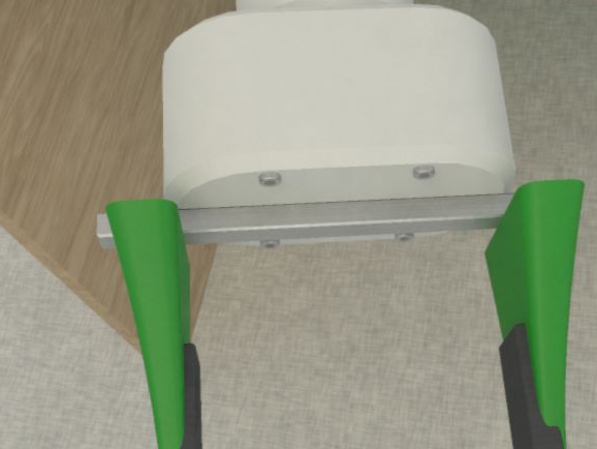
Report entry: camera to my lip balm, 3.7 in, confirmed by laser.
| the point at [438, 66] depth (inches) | 9.3 |
